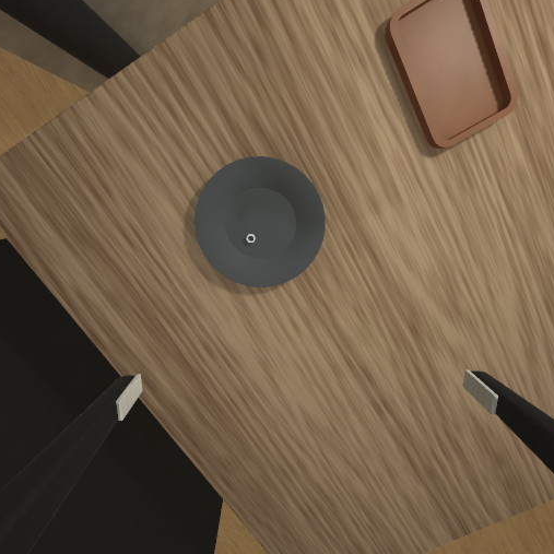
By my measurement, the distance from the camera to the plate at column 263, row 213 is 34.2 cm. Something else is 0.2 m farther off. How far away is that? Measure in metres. 0.542 m
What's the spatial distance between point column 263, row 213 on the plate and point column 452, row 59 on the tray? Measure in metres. 0.248 m
